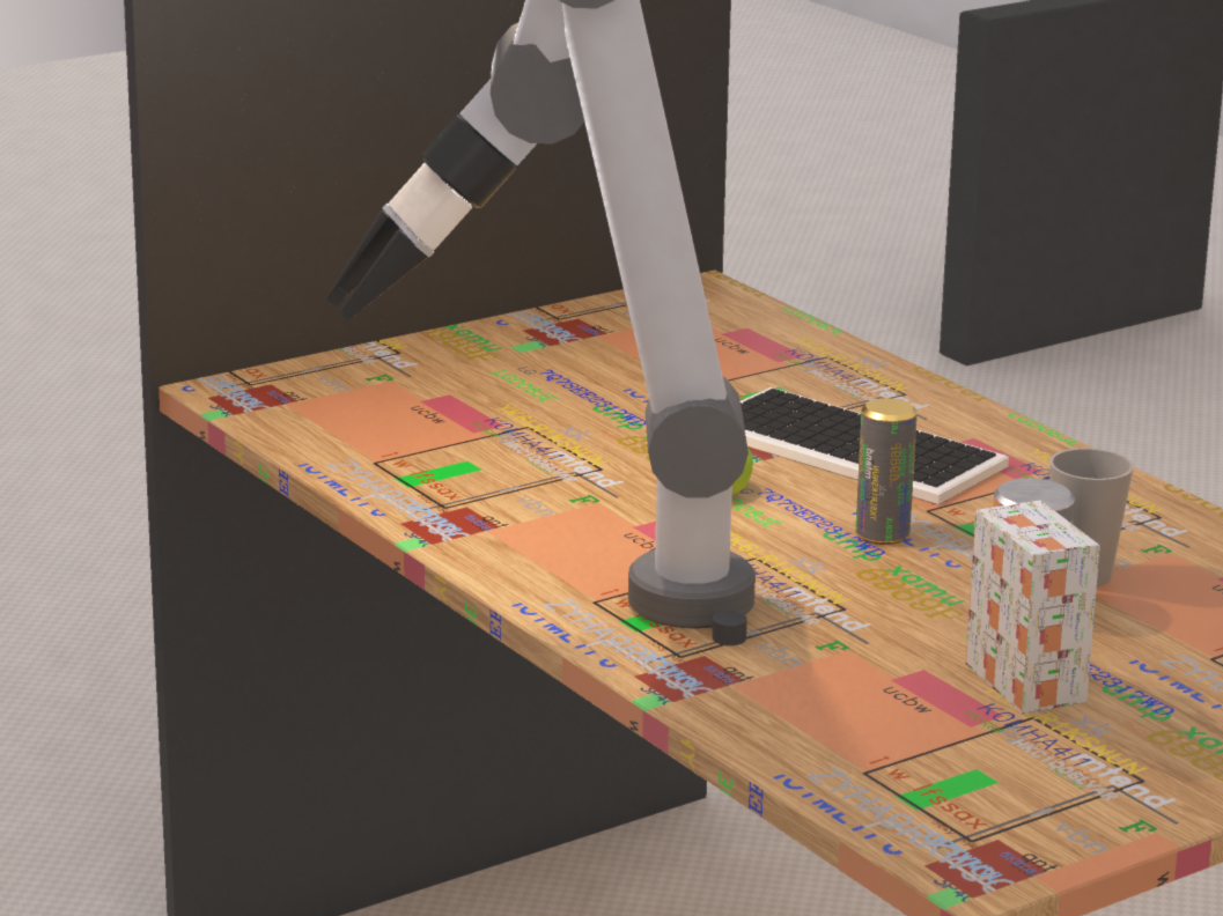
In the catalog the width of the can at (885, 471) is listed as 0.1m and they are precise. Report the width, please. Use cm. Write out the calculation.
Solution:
Physical span = 10.0 cm, as given
No estimate is needed, so the answer is 10.0 cm.
